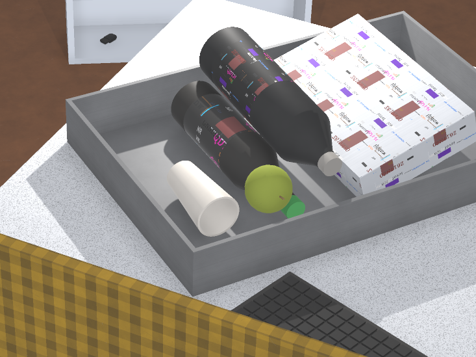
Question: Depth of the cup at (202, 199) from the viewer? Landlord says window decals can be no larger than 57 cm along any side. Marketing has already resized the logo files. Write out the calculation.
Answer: Actual size ≈ 5.4 cm
Opposite edges: (187, 211), (215, 183)
Size in pixels = sqrt((215 - 187)^2 + (211 - 183)^2) = 40 px
Focal length ≈ 1510 px
Depth = focal length * actual size / size in pixels = 1510 * 5.4 / 40 = 203.9 cm
